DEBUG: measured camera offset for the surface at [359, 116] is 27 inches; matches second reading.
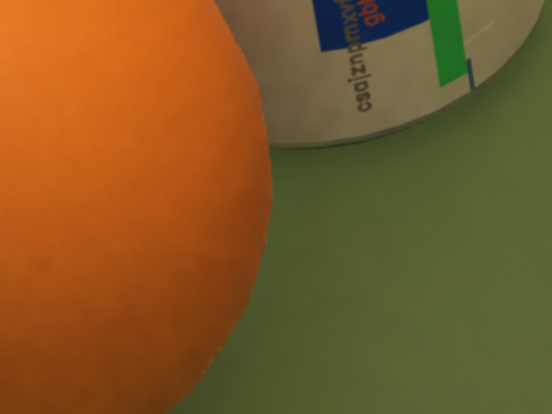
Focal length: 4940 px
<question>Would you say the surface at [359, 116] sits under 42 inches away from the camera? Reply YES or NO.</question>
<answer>YES</answer>
